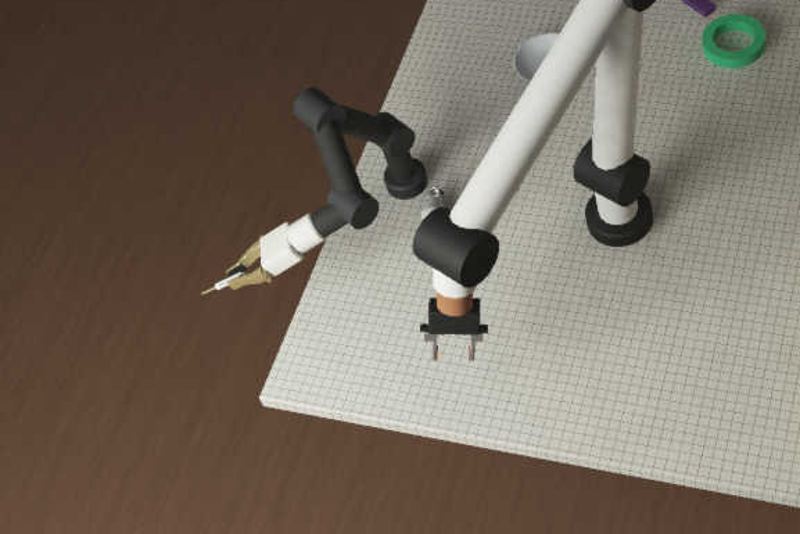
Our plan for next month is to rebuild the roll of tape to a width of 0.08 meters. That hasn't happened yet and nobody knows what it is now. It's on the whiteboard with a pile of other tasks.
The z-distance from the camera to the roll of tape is 2.65 meters.
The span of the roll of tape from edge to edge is 0.11 meters.
